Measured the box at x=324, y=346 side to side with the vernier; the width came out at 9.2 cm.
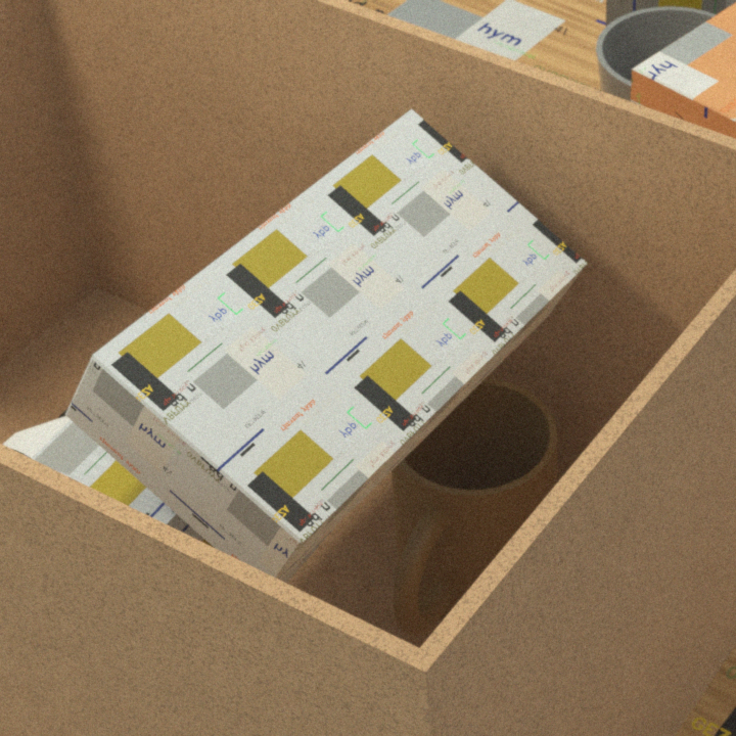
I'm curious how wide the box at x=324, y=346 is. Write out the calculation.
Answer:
Actual size ≈ 9.2 cm (from the question)
No estimate is needed, so the answer is 9.2 cm.
